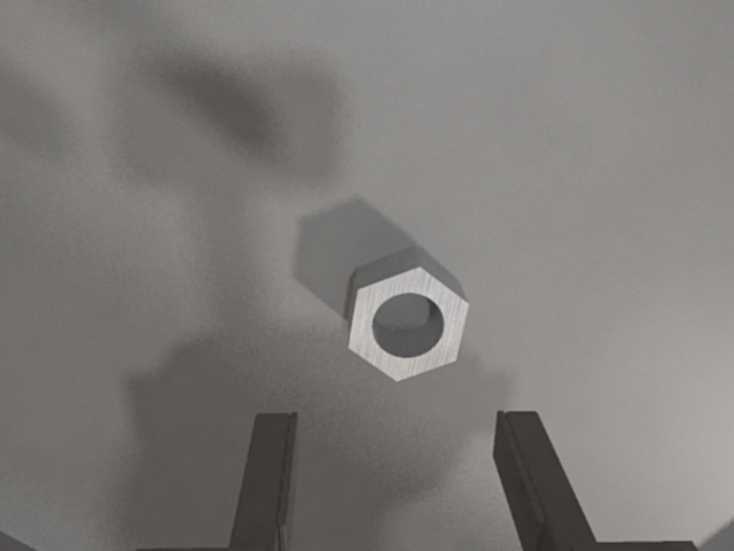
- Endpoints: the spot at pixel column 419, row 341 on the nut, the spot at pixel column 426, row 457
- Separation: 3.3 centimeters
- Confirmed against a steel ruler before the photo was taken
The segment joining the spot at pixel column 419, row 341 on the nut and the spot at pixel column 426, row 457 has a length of 3.3 centimeters.
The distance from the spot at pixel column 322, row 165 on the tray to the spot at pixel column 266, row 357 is 4.2 centimeters.
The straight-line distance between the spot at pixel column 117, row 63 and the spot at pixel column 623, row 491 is 14.1 centimeters.
